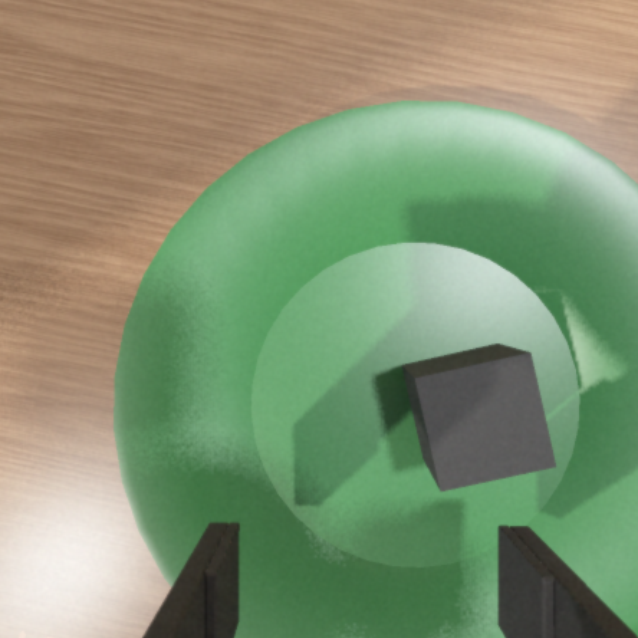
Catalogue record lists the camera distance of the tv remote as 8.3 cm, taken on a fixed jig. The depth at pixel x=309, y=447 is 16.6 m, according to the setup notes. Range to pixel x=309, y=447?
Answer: It looks closer to 16.6 cm, so I'd double-check that 16.6 m.
